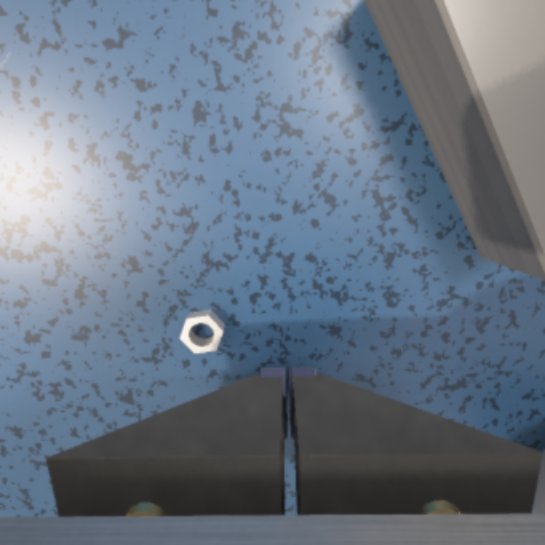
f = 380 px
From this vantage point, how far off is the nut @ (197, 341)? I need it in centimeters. The camera is separated from the nut @ (197, 341) by 9.9 cm.
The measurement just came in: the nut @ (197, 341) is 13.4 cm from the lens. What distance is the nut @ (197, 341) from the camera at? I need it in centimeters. The distance from the camera to the nut @ (197, 341) is 13.4 cm.
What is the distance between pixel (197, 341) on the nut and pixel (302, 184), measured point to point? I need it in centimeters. Going straight from pixel (197, 341) on the nut to pixel (302, 184) covers 6.5 cm.
